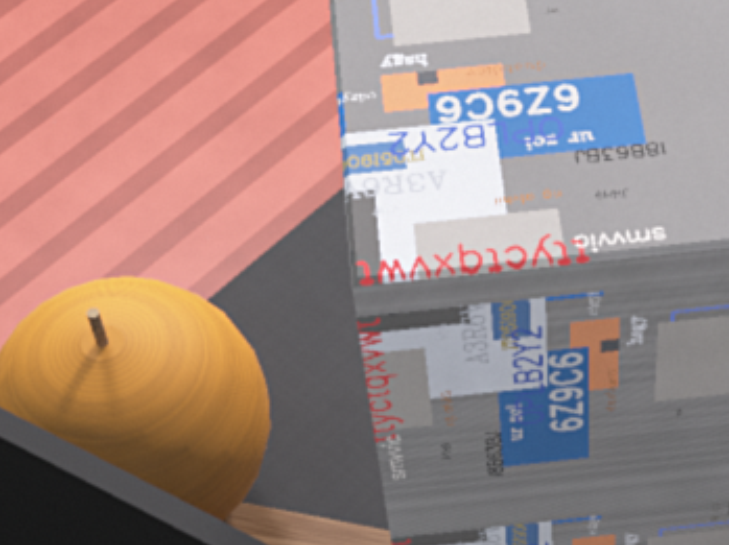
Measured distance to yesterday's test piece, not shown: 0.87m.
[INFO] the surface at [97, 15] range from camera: 1.64m.
